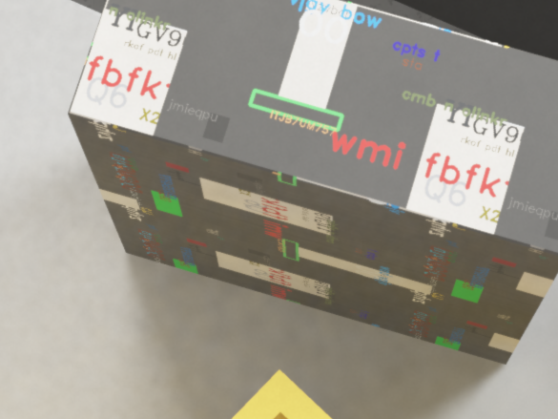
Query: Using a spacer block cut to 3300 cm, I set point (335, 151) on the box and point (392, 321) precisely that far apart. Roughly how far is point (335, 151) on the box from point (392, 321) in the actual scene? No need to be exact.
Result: 3300 cm can't be right. It looks like about 19 cm.
